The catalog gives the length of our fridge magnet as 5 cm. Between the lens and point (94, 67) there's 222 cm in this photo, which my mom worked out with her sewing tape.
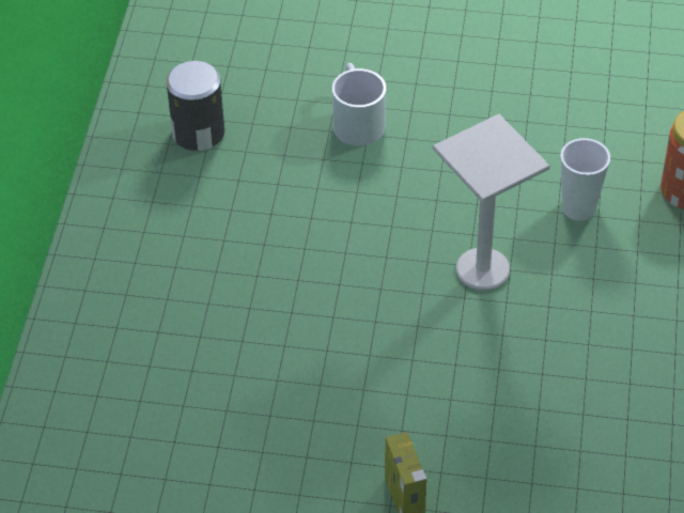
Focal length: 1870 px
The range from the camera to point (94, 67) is 222 cm.
